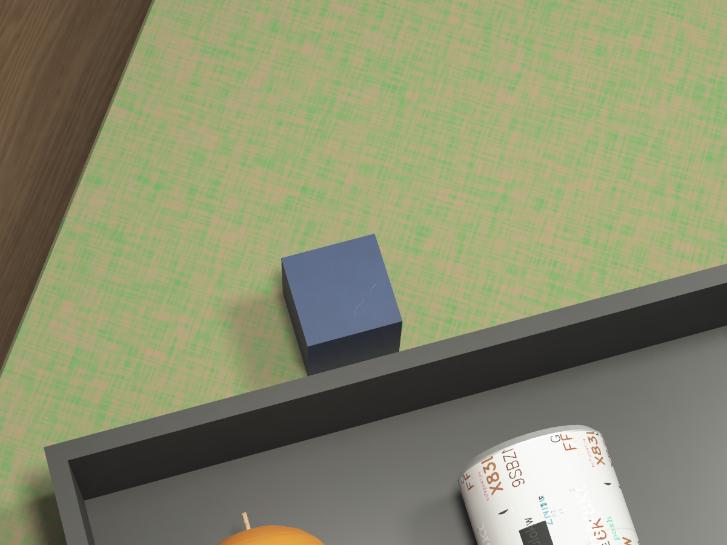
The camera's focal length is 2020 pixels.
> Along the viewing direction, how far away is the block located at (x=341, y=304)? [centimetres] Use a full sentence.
The distance between the lens and the block located at (x=341, y=304) is 100.7 centimeters.
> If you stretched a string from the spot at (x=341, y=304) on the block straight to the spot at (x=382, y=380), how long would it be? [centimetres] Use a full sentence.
Between the spot at (x=341, y=304) on the block and the spot at (x=382, y=380), the distance is 5.3 centimeters.
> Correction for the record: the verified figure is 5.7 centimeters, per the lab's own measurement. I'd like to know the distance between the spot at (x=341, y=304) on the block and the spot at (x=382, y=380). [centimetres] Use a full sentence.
Between the spot at (x=341, y=304) on the block and the spot at (x=382, y=380), the distance is 5.7 centimeters.
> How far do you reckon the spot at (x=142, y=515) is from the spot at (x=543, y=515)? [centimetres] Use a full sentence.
Taking depth into account, the spot at (x=142, y=515) and the spot at (x=543, y=515) are 22.4 centimeters apart.
